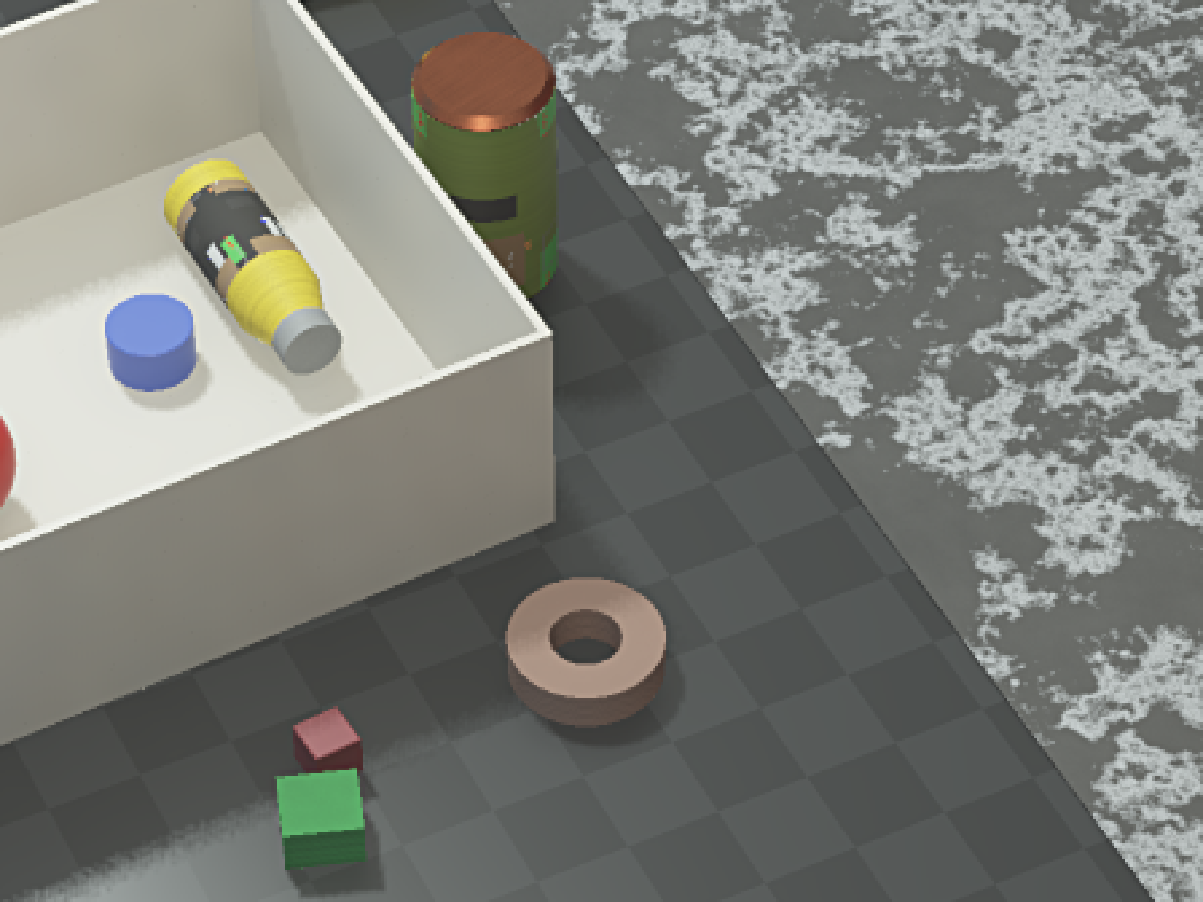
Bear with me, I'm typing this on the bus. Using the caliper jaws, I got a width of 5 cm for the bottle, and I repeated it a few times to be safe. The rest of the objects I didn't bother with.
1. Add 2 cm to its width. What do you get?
7 cm
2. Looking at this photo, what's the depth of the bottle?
249 cm
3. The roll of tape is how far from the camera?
231 cm
